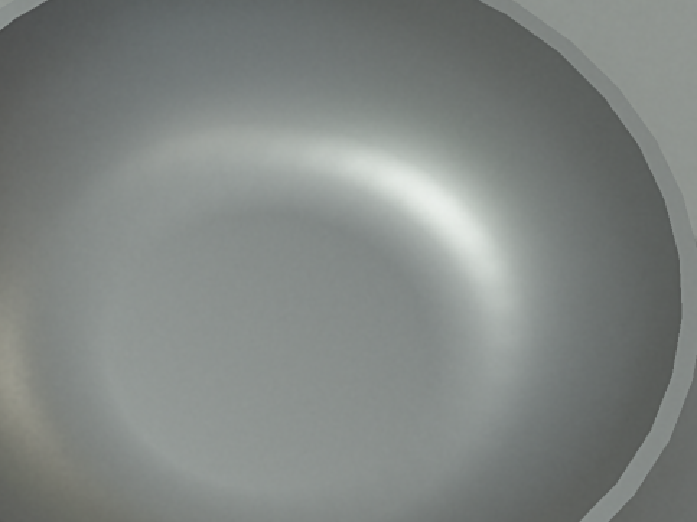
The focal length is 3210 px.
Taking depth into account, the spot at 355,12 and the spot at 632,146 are 52mm apart.
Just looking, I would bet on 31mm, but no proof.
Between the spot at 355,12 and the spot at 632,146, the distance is 52mm.
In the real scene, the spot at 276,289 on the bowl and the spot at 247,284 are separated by 5mm, point to point.
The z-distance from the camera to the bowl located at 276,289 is 503mm.
